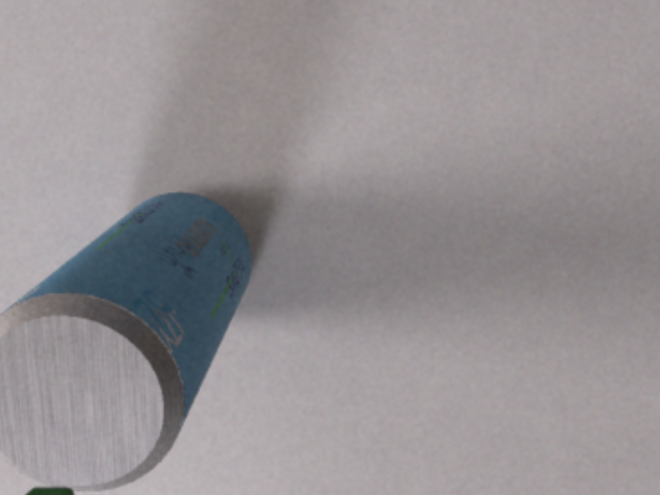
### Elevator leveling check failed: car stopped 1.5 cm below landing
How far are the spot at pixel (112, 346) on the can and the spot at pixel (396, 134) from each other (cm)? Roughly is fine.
Approximately 16 cm.

